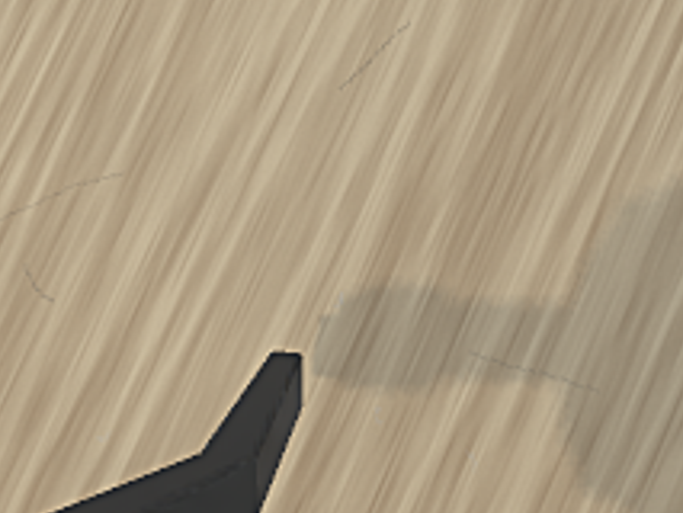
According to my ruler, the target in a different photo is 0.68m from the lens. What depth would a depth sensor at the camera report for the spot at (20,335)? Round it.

0.14m.

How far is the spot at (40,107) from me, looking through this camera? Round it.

0.14m.

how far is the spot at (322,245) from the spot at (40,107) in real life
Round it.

0.06m.

